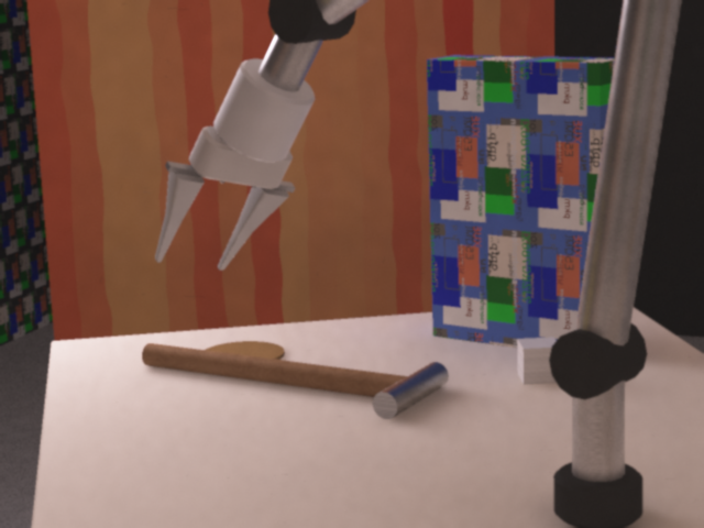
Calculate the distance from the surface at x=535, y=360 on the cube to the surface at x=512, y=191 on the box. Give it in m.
0.202m

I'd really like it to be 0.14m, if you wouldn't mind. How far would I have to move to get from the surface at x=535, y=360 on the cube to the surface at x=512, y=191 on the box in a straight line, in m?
0.202m

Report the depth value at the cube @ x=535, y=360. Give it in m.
1.479m

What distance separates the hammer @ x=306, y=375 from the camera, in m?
1.481m

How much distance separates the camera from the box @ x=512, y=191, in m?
1.58m

